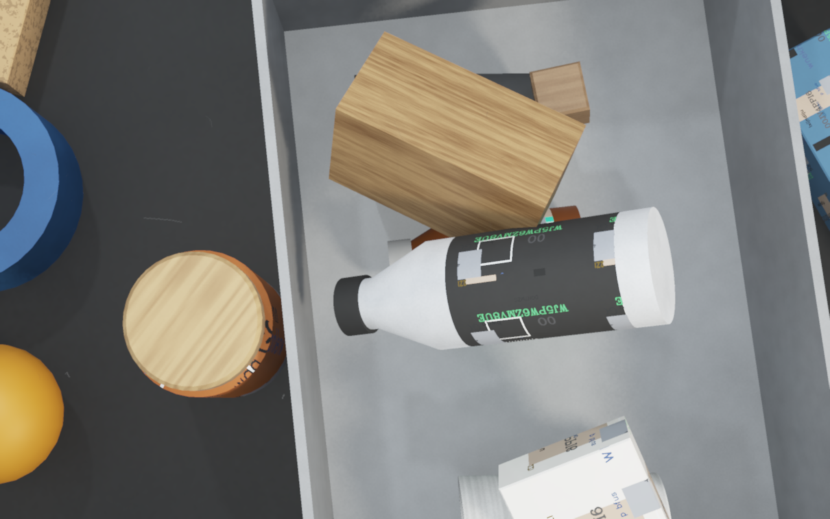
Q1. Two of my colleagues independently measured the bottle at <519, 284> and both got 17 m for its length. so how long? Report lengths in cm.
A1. I think there's been a mix-up: it looks like 16.6 cm, not 17 m.

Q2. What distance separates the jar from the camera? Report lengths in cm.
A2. 56.9 cm.

